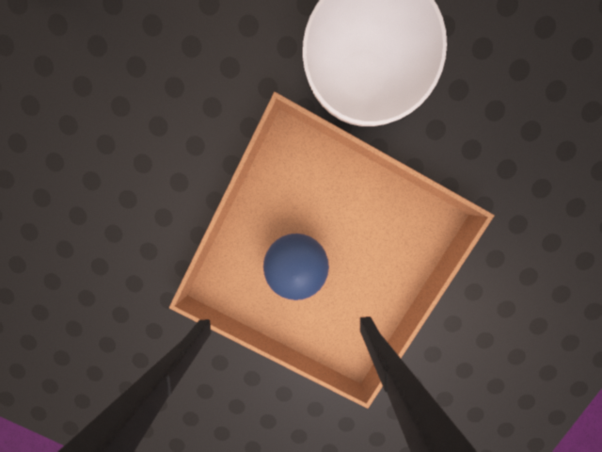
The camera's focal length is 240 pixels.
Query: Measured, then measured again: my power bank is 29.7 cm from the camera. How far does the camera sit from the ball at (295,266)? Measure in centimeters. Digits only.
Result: 21.5
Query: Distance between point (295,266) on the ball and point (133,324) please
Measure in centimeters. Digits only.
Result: 23.6
